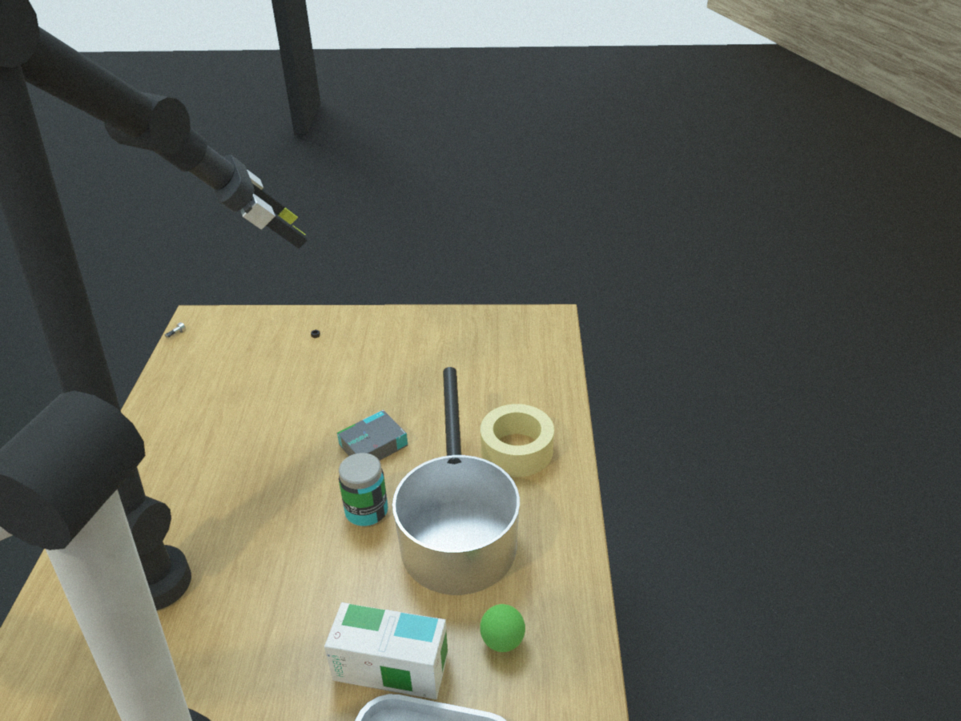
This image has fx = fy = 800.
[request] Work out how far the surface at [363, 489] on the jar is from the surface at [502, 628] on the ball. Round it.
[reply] roughly 0.28 m
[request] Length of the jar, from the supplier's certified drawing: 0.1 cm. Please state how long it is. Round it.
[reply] 0.1 cm can't be right. It looks like about 0.1 m.
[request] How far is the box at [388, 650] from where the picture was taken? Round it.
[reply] roughly 0.92 m
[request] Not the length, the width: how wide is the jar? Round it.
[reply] roughly 0.06 m
